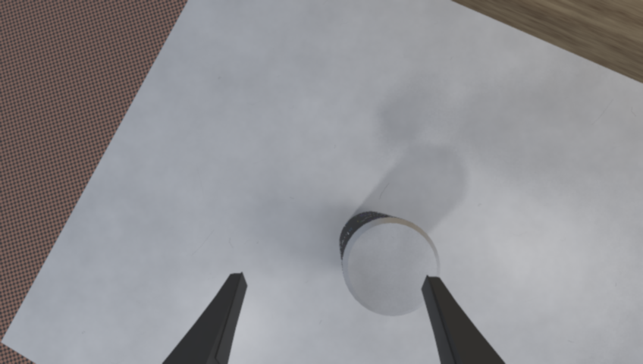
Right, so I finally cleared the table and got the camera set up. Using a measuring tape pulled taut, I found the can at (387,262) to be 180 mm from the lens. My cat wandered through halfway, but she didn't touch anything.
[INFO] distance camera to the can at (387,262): 180 mm
